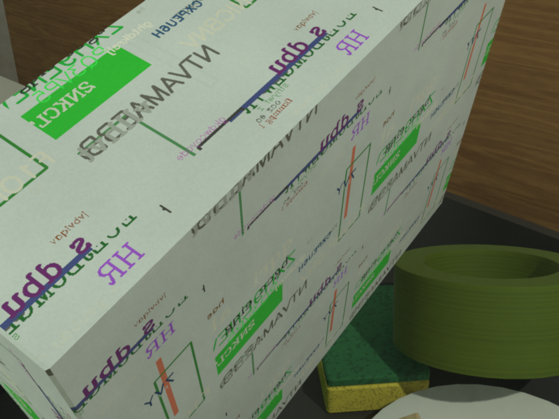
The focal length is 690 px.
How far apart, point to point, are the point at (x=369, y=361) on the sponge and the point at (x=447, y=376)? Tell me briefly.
Straight line: 62 mm.
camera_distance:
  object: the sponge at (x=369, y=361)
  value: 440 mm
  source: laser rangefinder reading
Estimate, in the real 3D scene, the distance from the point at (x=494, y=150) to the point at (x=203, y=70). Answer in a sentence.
I get 700 mm.
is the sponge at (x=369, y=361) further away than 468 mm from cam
nope
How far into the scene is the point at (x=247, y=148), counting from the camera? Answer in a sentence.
The camera is 174 mm from the point at (x=247, y=148).
